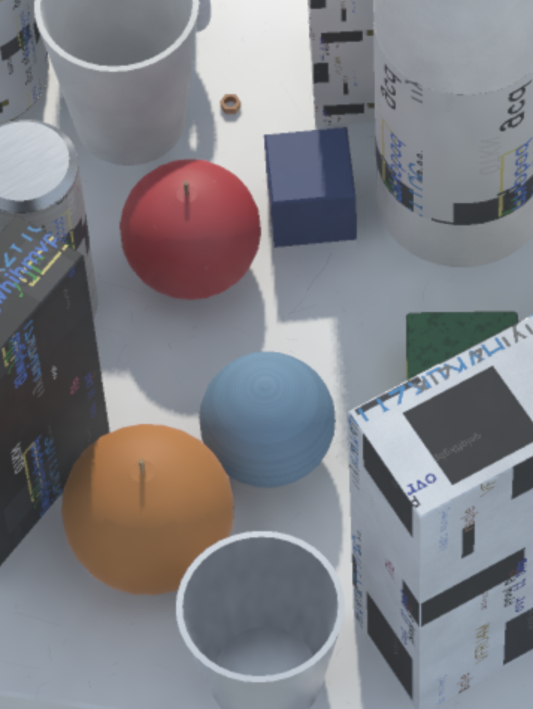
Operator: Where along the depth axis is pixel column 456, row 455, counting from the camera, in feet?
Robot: 5 feet.
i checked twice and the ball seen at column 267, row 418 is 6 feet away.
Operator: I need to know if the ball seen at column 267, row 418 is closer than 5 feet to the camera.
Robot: No.
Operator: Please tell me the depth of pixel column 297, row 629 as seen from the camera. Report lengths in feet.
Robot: 6 feet.
